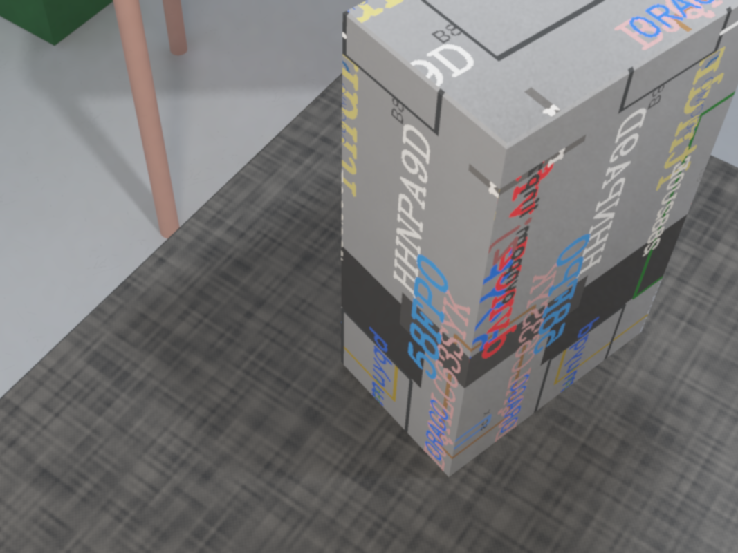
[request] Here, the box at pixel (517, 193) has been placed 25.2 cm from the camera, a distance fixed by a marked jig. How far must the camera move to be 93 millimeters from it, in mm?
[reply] 159 millimeters.
